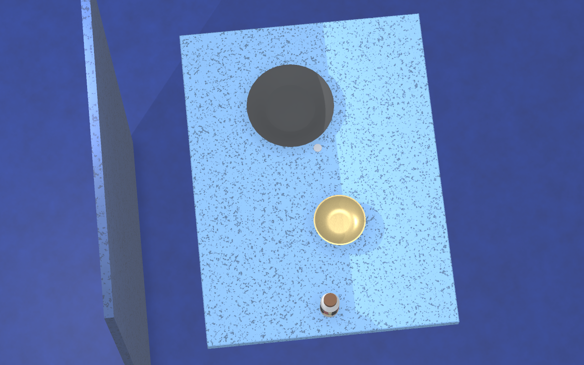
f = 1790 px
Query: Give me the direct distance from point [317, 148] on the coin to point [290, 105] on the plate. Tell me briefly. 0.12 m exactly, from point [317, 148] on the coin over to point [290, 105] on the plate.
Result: 0.12 m, going by the figure you gave.
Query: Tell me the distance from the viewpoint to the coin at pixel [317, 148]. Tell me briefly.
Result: The camera is 4.1 m from the coin at pixel [317, 148].
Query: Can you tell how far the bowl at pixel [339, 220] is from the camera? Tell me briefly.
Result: The camera is 4.05 m from the bowl at pixel [339, 220].
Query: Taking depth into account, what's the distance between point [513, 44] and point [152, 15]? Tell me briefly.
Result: Straight line: 1.02 m.
